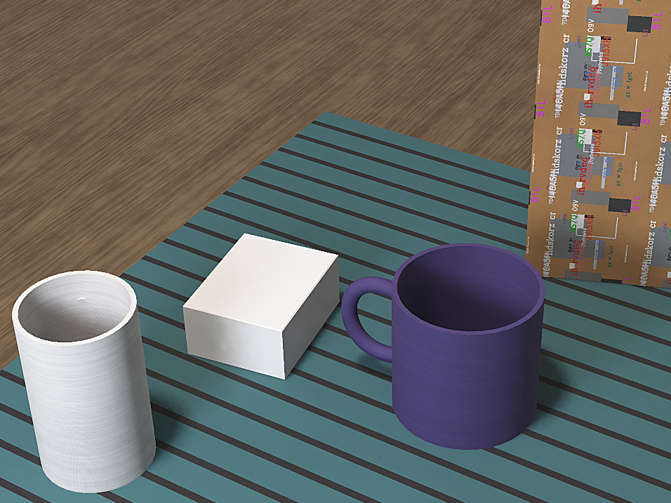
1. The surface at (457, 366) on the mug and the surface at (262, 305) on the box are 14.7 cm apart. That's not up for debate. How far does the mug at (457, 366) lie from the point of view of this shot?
79.5 cm
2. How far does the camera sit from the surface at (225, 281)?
90.5 cm
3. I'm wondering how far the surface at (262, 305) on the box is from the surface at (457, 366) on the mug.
14.7 cm
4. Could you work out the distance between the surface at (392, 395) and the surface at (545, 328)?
12.1 cm
